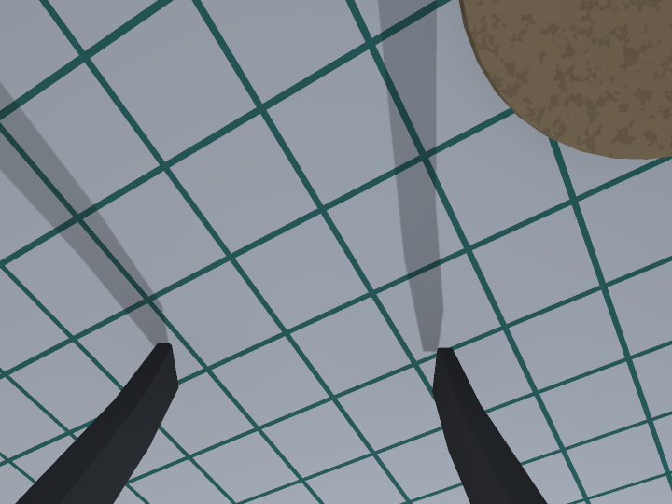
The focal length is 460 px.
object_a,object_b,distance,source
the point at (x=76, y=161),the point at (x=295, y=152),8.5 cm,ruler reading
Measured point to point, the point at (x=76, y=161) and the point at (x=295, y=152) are 8.5 cm apart.
